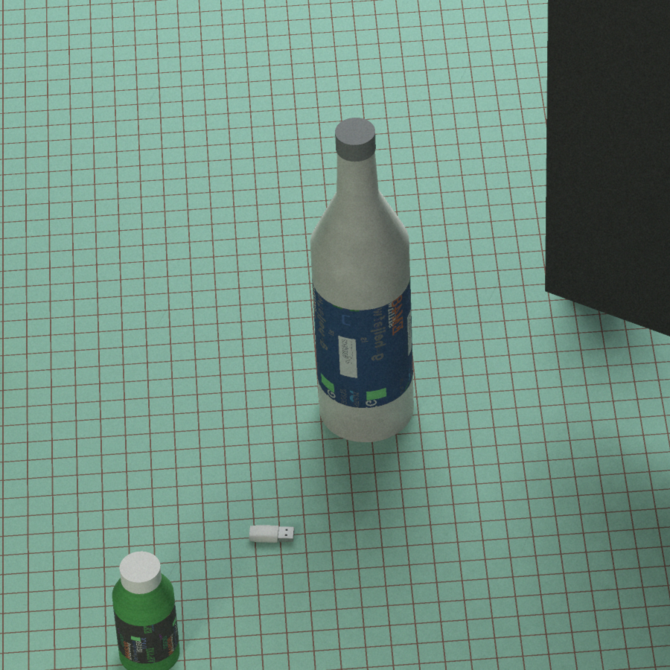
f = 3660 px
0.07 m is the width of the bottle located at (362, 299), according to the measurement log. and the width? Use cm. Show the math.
Physical span = 7.0 cm (given)
So the width is 7.0 cm.
